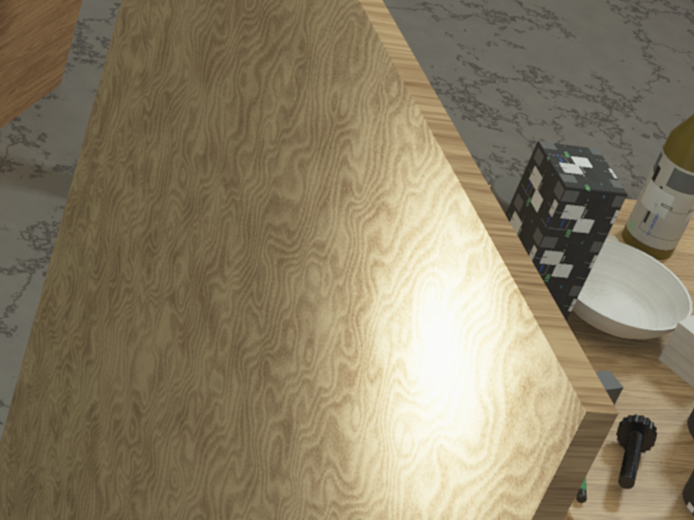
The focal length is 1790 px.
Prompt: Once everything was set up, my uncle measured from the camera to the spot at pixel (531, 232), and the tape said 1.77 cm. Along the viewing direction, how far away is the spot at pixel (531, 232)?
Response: Roughly 1.77 m. The 1.77 cm figure must have the wrong number or unit.

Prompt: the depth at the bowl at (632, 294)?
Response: 1.97 m

